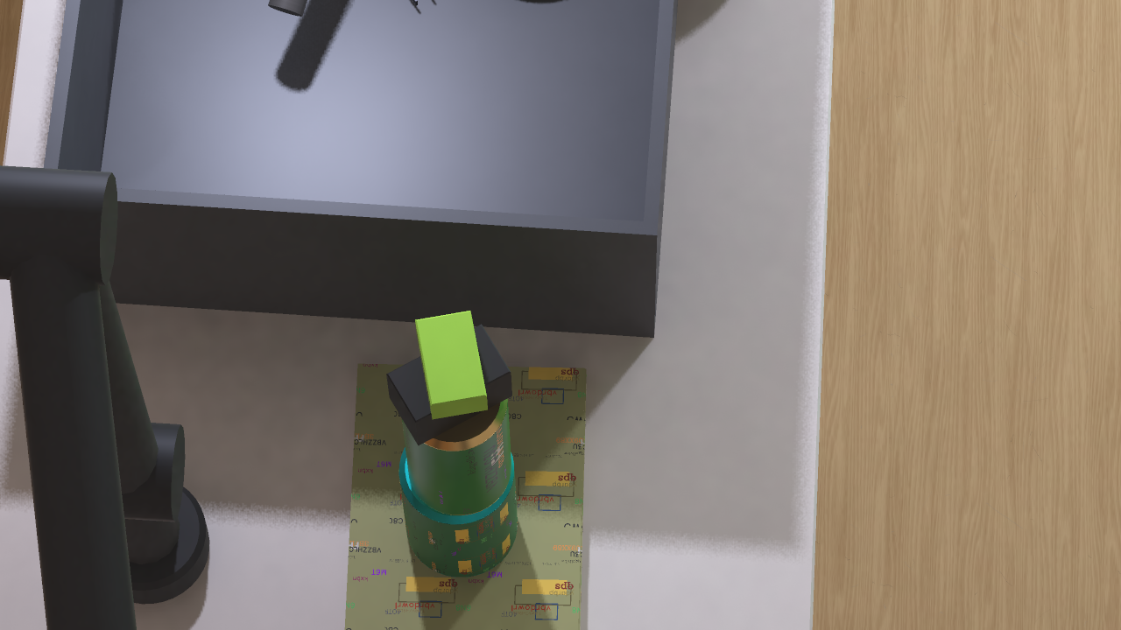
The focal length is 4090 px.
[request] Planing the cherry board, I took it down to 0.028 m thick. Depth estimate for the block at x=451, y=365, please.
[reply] 2.45 m.
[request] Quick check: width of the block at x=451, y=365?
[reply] 0.03 m.
